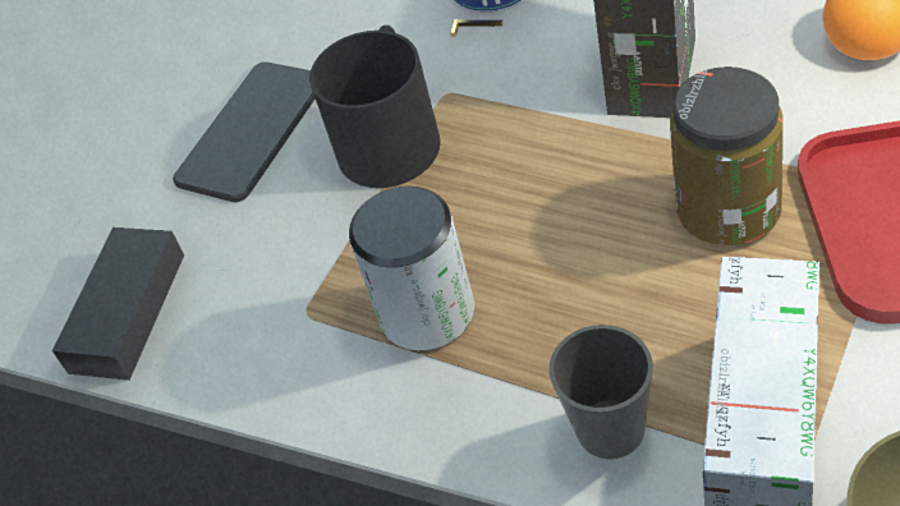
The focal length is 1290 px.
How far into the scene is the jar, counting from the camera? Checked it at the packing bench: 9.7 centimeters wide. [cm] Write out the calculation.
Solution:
True size ~ 9.7 cm (given)
Edge pixels: (673, 155), (781, 155)
Size in the image = 781 - 673 = 108 px
Distance from the camera = focal length * true size / size in the image = 1290 * 9.7 / 108 = 115.9 cm
